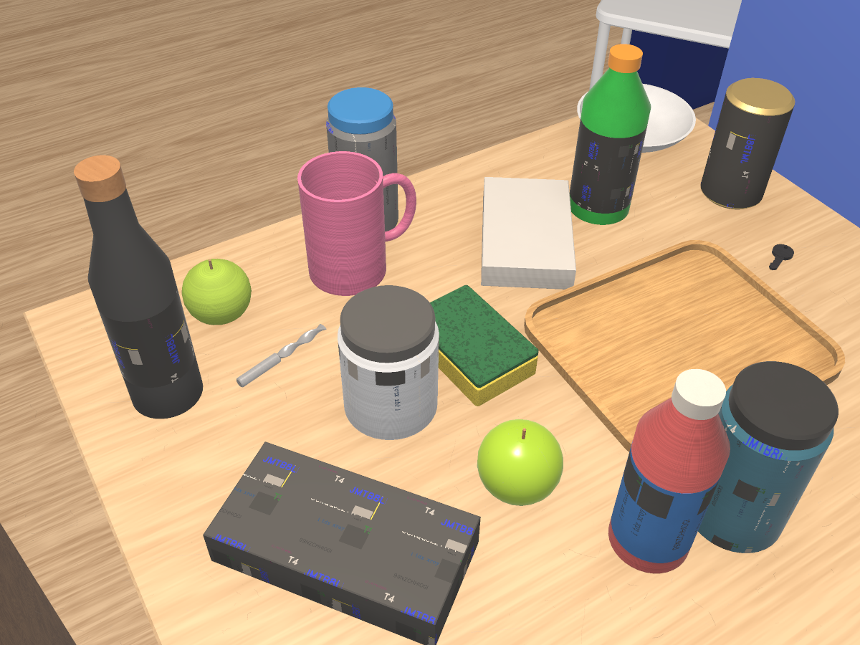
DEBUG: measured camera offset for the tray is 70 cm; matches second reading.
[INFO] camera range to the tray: 70 cm
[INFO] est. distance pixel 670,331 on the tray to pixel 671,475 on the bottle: 23.7 cm
